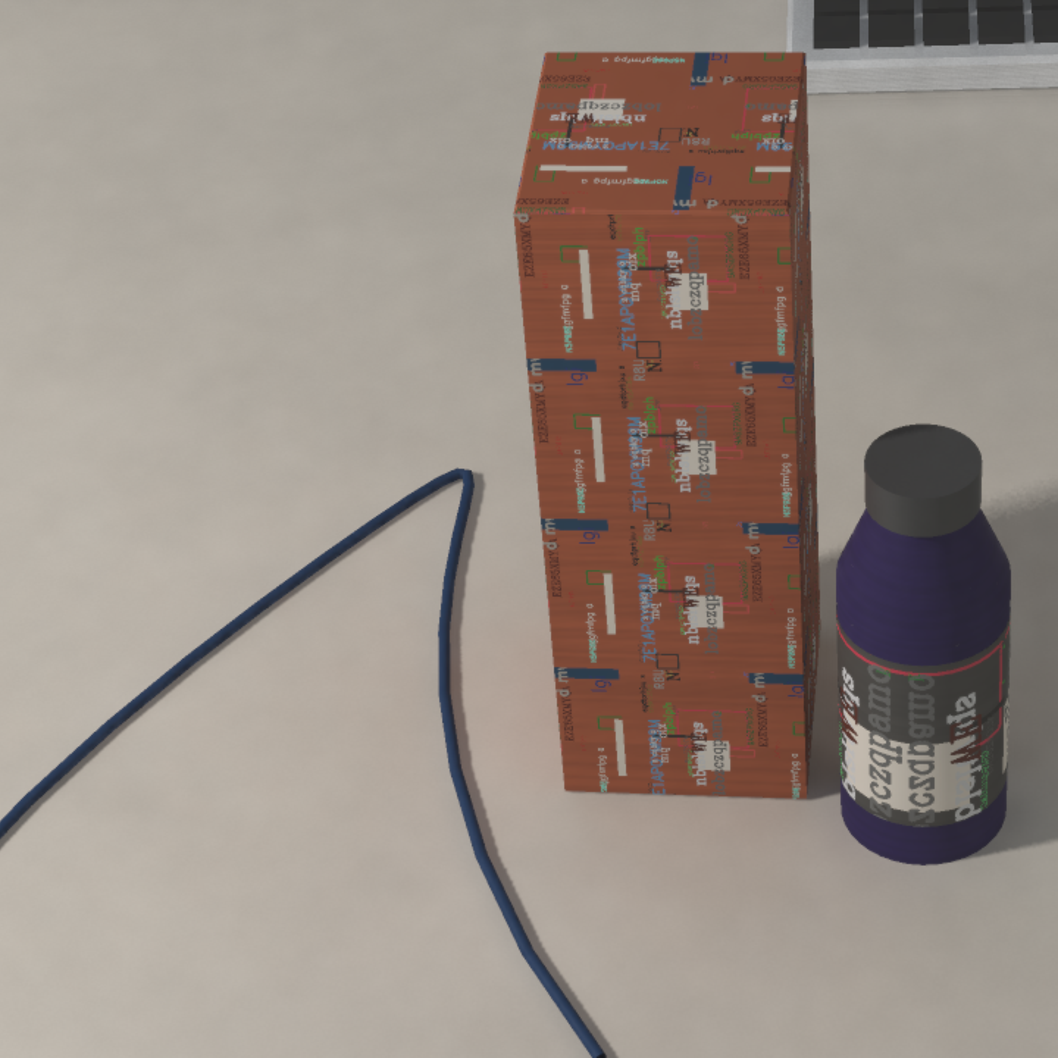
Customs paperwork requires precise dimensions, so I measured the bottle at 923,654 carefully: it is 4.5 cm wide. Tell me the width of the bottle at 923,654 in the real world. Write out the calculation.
Physical size ≈ 4.5 cm (from the question)
No estimate is needed, so the answer is 4.5 cm.
